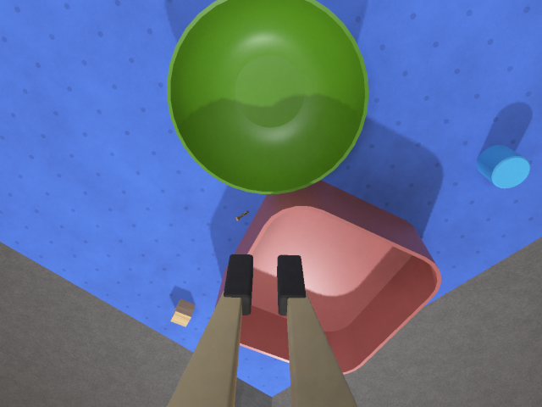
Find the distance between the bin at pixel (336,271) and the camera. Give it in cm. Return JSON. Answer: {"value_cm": 44}
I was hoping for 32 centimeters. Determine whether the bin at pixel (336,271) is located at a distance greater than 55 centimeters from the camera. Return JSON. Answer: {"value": false}
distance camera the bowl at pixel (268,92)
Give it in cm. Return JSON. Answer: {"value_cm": 33}
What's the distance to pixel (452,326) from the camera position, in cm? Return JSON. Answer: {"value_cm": 154}
